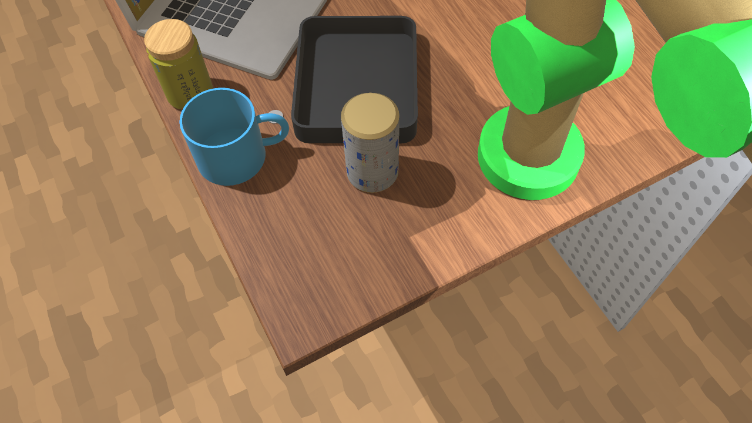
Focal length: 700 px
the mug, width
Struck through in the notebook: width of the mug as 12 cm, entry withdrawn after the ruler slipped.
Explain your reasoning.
Distance ≈ 87.0 cm
Edge pixels: (187, 103), (263, 162)
Apparent size = √((263 − 187)² + (162 − 103)²) = 96 px
Physical size = distance × apparent size / focal length = 87.0 × 96 / 700 = 11.9 cm
